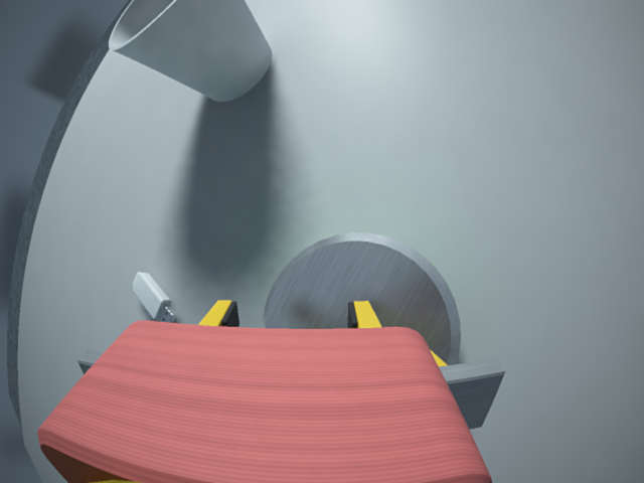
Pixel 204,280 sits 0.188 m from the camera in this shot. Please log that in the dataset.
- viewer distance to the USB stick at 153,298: 0.191 m.
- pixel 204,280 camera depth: 0.188 m.
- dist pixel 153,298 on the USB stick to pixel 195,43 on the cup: 0.169 m.
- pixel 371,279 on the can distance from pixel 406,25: 0.172 m.
